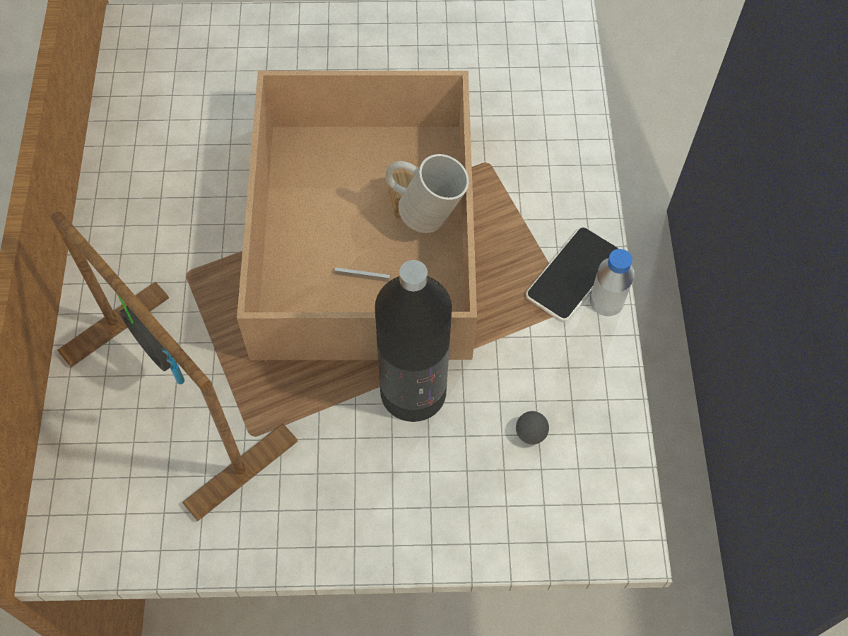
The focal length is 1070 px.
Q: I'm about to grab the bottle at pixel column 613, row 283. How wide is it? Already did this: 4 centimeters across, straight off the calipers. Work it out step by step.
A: Actual size = 4.0 cm (from the question)
No estimate is needed, so the answer is 4.0 cm.
